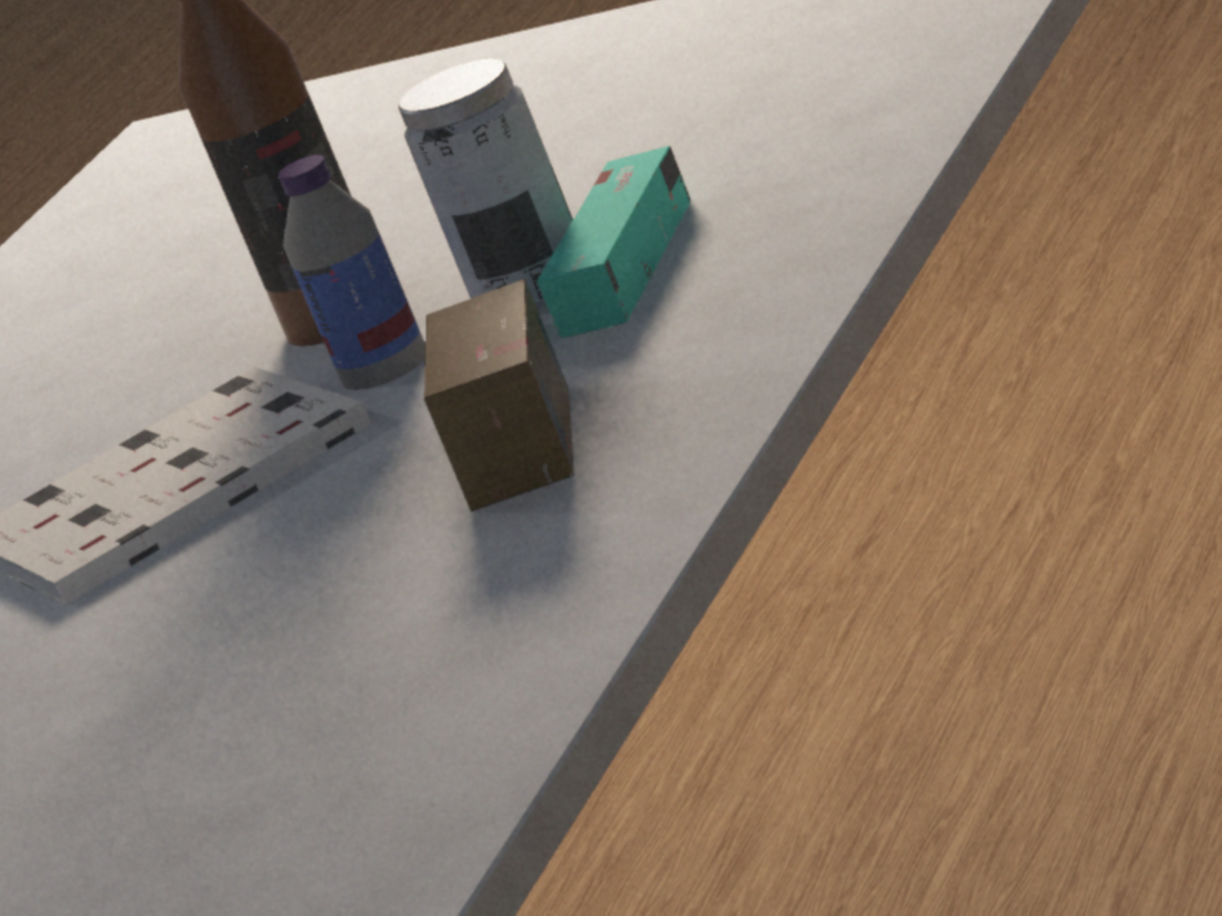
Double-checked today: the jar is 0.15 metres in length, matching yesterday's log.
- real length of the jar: 0.15 metres
